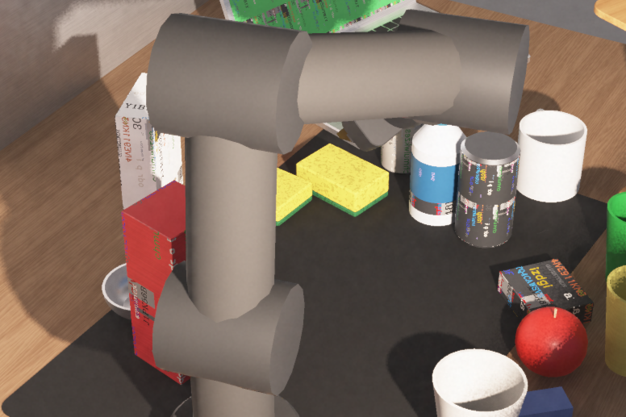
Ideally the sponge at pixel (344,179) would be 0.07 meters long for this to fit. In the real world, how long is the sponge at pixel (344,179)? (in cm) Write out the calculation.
Depth ≈ 163.9 cm
Edge pixels: (302, 160), (380, 199)
Size in pixels = √((380 - 302)² + (199 - 160)²) = 87 px
Focal length ≈ 1350 px
Real size = depth × size in pixels / focal length = 163.9 × 87 / 1350 = 10.6 cm
